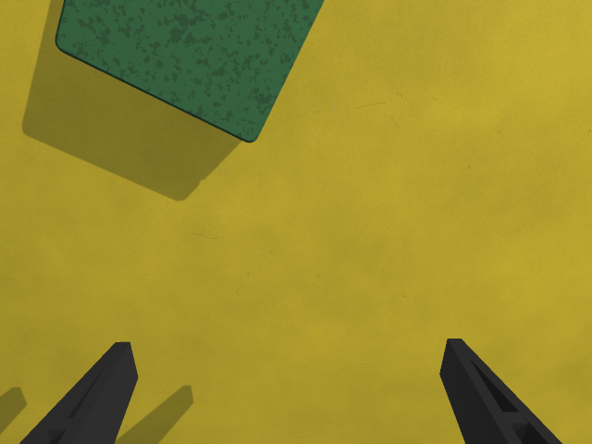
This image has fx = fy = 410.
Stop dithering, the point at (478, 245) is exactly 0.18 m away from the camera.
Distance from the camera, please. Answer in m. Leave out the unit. 0.18
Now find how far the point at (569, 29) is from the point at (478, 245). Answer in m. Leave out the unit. 0.088
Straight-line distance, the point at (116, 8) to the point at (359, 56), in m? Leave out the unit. 0.079
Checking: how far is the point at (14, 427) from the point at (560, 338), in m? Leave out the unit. 0.293
